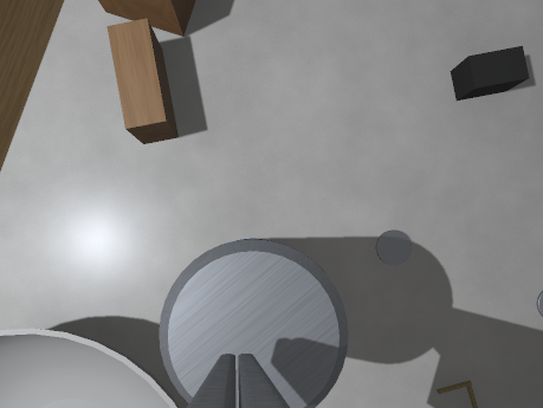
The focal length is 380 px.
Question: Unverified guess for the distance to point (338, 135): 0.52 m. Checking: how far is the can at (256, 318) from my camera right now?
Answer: Maybe 0.125 m.

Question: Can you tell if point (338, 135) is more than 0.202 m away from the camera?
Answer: Yes.

